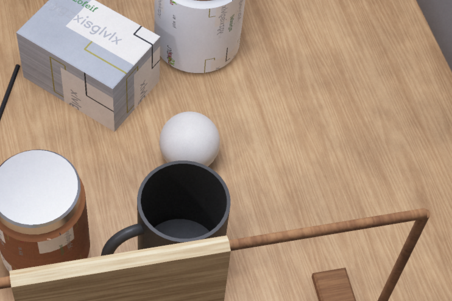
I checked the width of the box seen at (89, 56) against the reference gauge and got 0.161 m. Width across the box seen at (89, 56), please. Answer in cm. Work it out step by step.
Physical size ≈ 16.1 cm (as stated)
Answer: 16.1 cm
